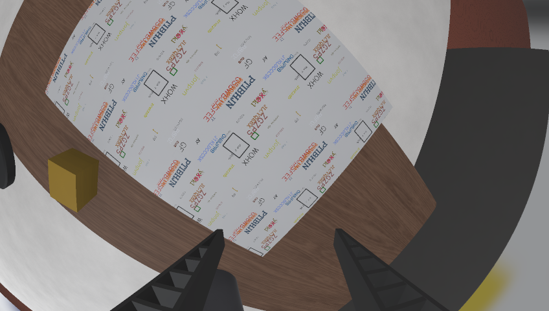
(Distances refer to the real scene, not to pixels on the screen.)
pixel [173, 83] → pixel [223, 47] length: 1.9 inches
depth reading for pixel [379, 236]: 9.3 inches
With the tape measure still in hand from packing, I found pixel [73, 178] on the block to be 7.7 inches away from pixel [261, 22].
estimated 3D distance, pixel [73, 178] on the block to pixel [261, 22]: 7.7 inches
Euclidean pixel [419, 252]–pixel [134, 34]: 24.3 inches
